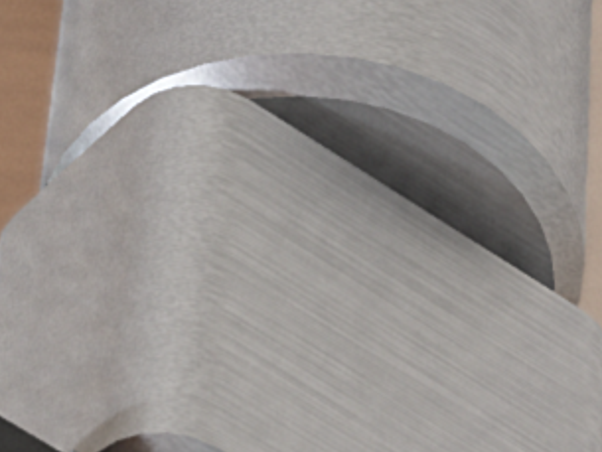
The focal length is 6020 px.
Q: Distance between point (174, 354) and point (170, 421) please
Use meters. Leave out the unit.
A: 0.009
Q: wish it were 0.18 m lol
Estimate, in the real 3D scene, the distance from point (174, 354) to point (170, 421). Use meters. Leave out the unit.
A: 0.009
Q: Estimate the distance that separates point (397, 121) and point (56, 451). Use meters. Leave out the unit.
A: 0.064
